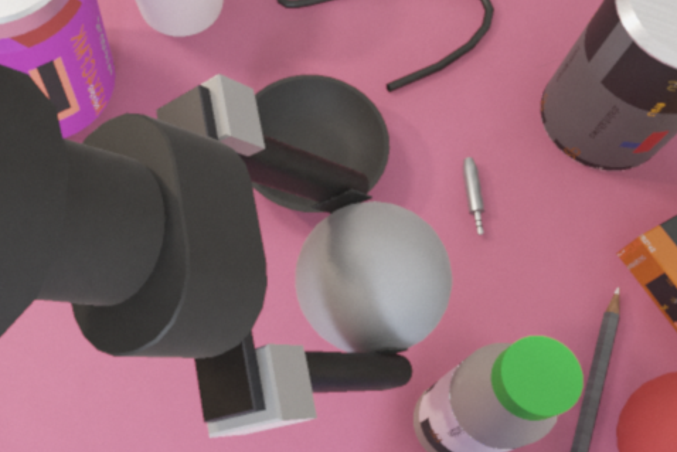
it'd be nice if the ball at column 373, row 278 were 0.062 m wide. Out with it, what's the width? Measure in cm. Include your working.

Depth ≈ 32.3 cm
Opposite edges: (296, 284), (450, 268)
Size in pixels = √((450 - 296)² + (284 - 268)²) = 155 px
Focal length ≈ 780 px
Real size = depth · size in pixels / focal length = 32.3 · 155 / 780 = 6.4 cm
